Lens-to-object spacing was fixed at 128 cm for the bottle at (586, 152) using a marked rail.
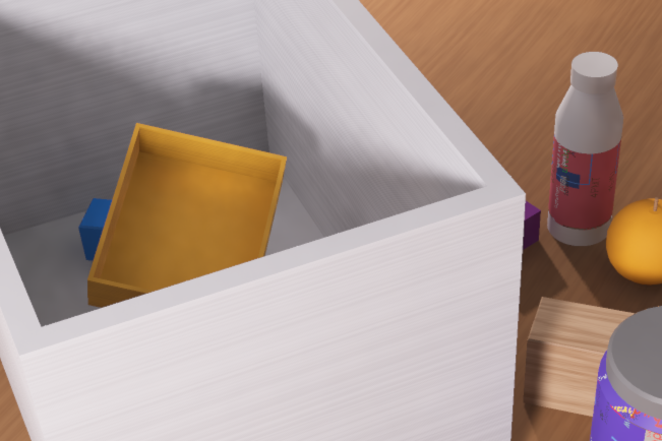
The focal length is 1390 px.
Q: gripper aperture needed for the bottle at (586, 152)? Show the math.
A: Distance ~ 128.0 cm, as given
Opposite edges: (554, 146), (620, 151)
Size in pixels = sqrt((620 - 554)**2 + (151 - 146)**2) = 66 px
Physical size = distance * size in pixels / focal length = 128.0 * 66 / 1390 = 6.1 cm
